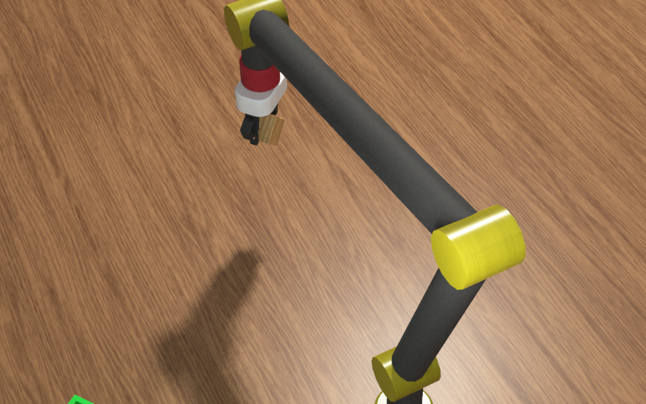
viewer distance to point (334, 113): 120.9cm
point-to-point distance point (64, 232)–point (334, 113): 70.8cm
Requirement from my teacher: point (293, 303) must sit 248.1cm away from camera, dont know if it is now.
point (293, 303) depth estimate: 162.5cm
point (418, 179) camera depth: 108.4cm
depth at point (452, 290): 107.8cm
